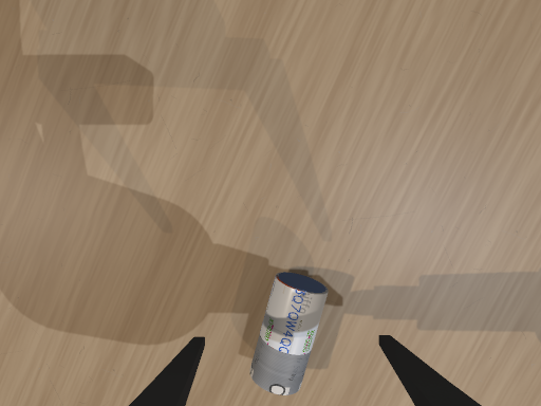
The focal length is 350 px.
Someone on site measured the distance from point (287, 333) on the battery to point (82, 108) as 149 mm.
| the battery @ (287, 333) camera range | 157 mm |
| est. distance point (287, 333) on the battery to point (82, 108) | 149 mm |
